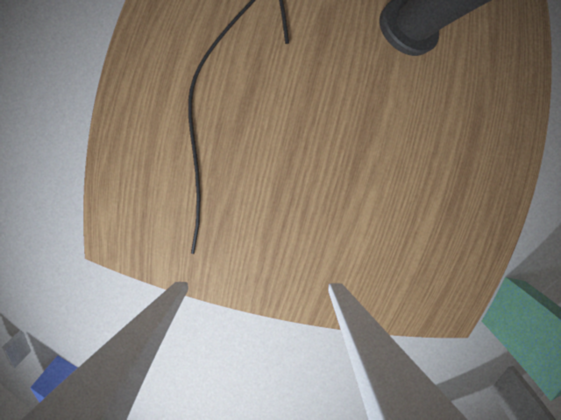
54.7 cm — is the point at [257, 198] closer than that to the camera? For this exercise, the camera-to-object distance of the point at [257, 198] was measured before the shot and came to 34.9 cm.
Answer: Yes.
